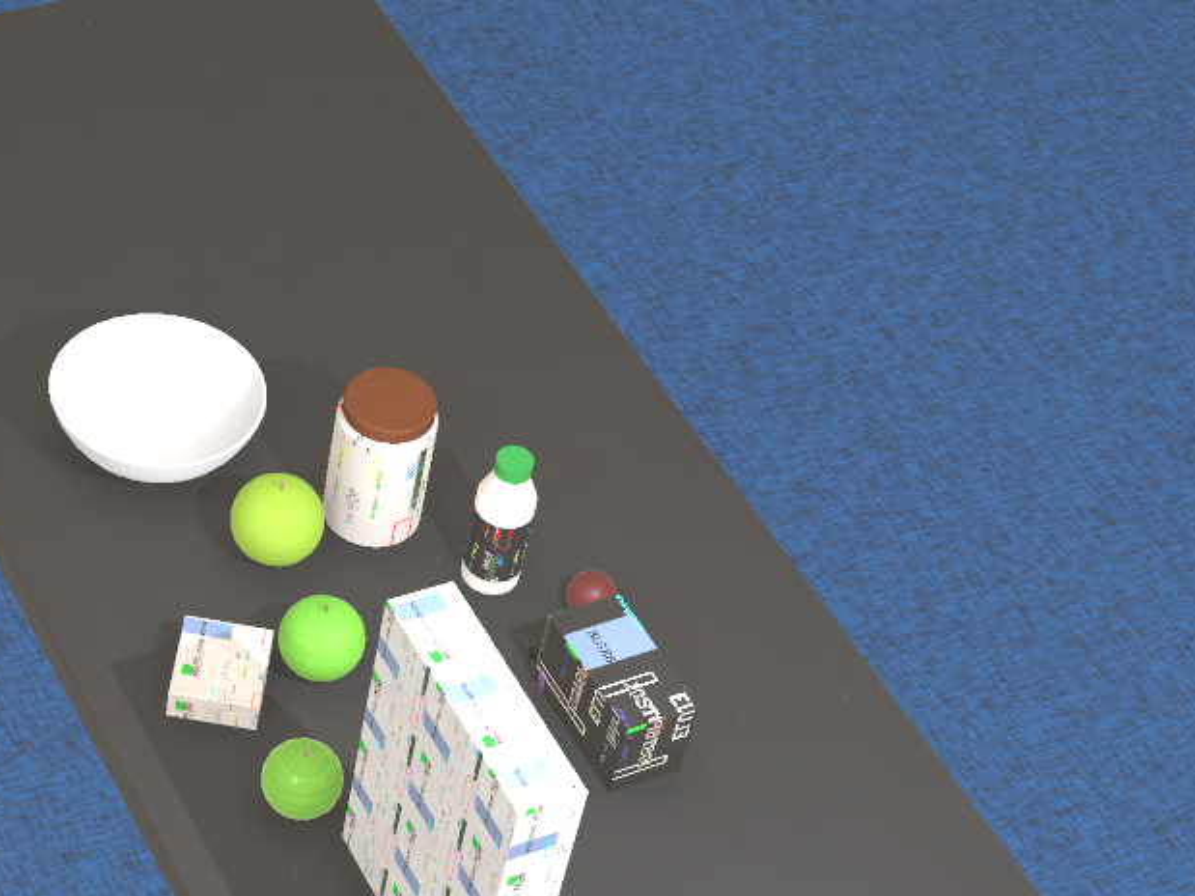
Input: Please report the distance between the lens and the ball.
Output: roughly 2.37m
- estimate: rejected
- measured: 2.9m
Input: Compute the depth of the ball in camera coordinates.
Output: 2.9m
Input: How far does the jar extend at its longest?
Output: roughly 0.18m
